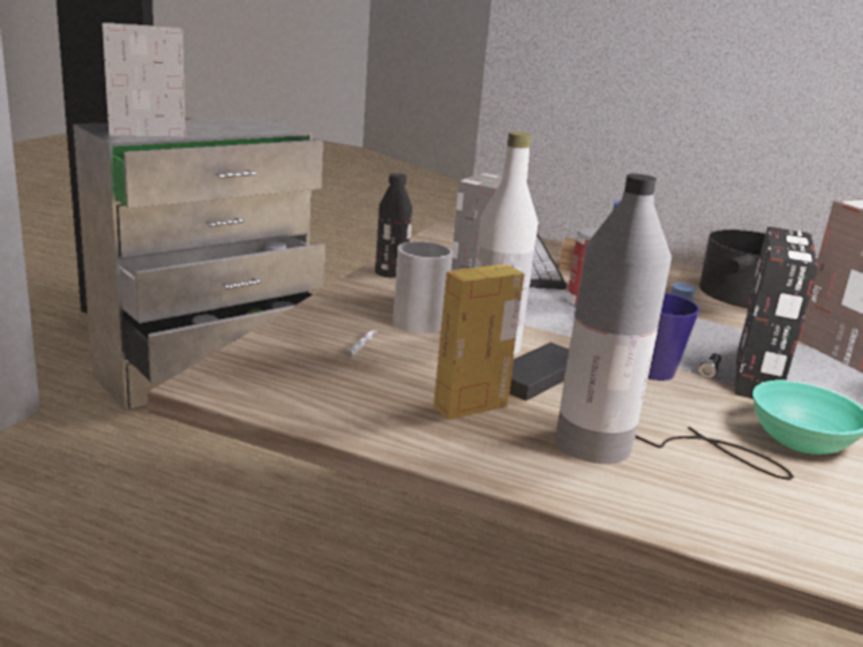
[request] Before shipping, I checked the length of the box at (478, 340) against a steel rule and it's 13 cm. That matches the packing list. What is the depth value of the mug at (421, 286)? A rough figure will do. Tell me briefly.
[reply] The camera is 87 cm from the mug at (421, 286).
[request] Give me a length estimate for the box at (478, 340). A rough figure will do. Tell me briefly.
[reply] 13 cm end to end.
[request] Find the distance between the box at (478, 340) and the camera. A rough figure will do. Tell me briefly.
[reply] Depth: 71 cm.
